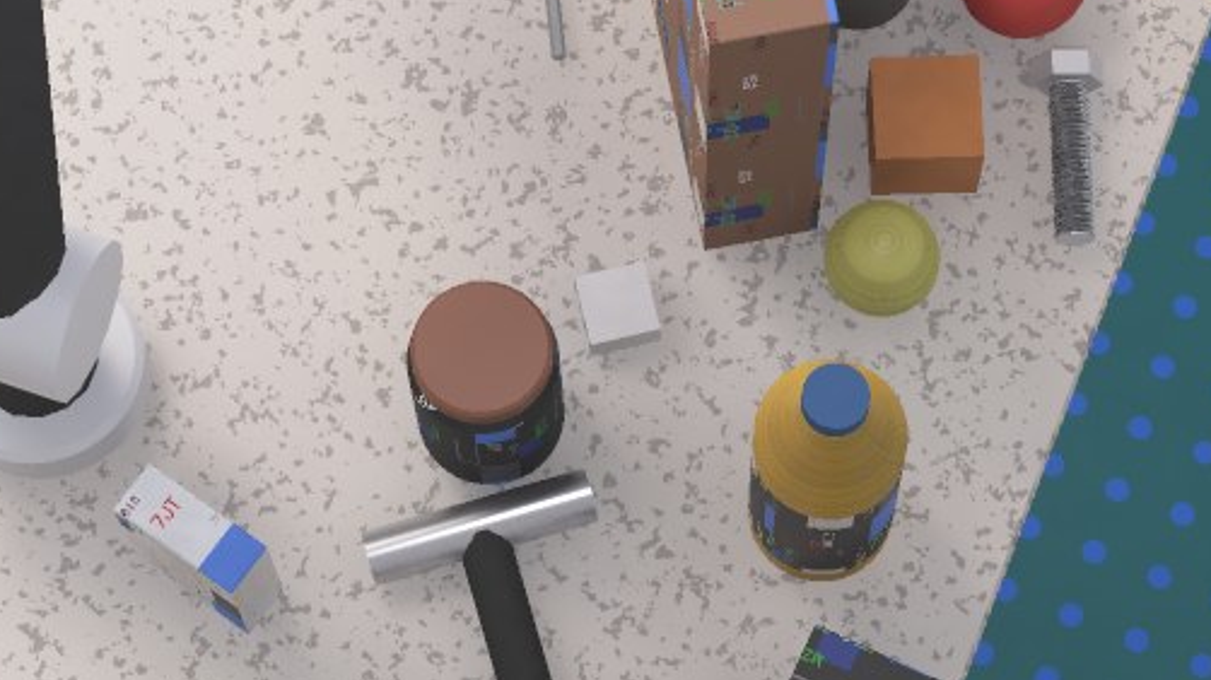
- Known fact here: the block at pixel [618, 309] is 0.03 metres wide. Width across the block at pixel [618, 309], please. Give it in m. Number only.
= 0.03
